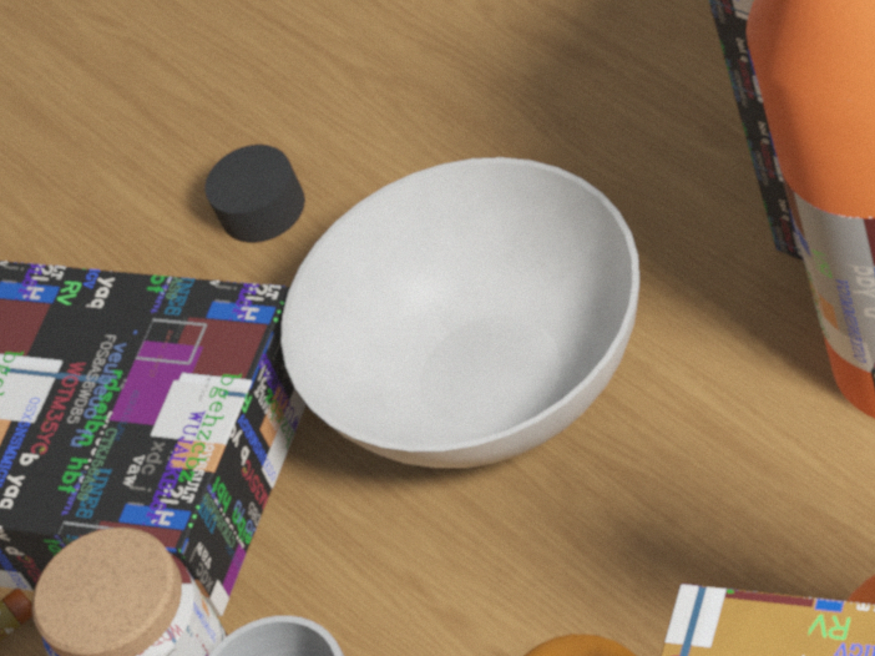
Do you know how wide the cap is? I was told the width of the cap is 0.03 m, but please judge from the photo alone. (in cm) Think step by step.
Distance ~ 146.7 cm
Edges: (216, 213), (295, 172)
Span in pixels = sqrt((295 - 216)**2 + (213 - 172)**2) = 89 px
Focal length ~ 2800 px
Physical span = distance * span in pixels / focal length = 146.7 * 89 / 2800 = 4.7 cm
